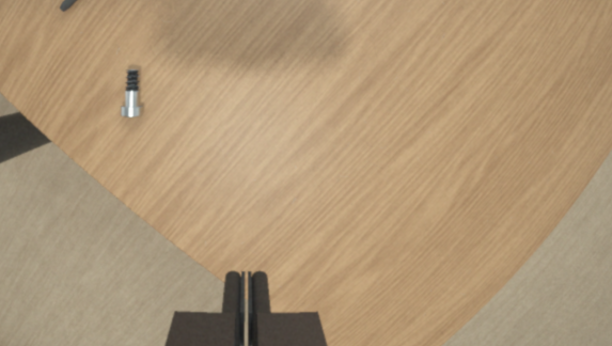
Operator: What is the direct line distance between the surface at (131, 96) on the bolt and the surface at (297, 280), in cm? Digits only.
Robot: 28.6
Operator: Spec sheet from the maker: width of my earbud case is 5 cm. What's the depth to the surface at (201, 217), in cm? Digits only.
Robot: 42.8
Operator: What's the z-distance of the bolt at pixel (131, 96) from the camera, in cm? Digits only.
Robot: 36.5
